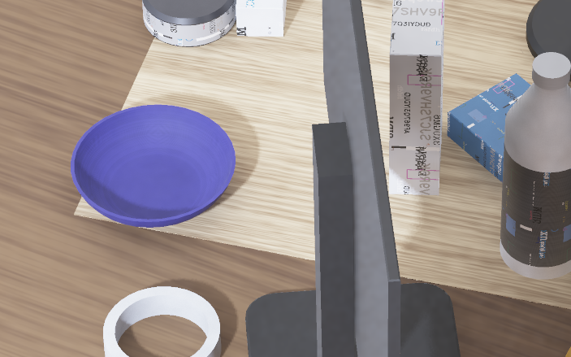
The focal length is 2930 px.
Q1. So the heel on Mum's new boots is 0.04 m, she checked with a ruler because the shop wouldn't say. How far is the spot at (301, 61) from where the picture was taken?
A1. It's about 2.62 m away.

